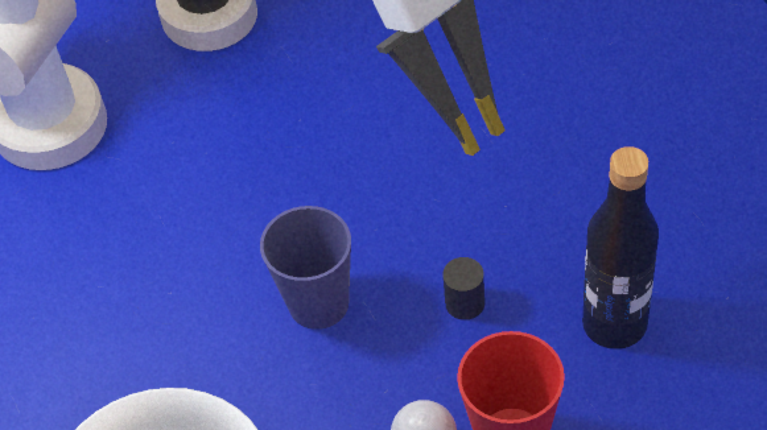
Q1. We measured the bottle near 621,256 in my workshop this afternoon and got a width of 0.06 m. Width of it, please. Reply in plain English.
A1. From what you told me, 0.06 m.

